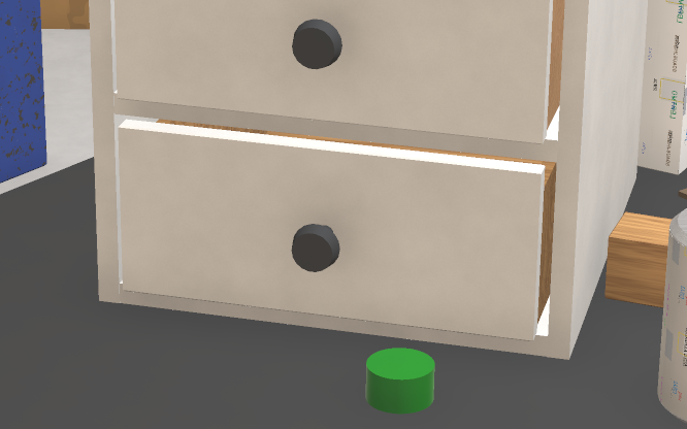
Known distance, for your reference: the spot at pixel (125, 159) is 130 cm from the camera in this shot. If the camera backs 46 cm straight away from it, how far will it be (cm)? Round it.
176 cm.
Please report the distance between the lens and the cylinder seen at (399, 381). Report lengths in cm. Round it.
122 cm.
